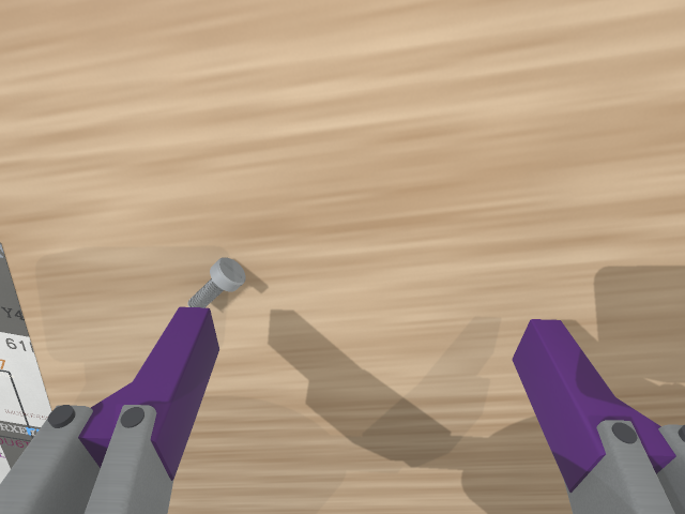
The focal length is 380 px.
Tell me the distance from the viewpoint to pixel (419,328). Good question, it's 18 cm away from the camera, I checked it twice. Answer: 18 cm
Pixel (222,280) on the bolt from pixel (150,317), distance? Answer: 5.9 cm
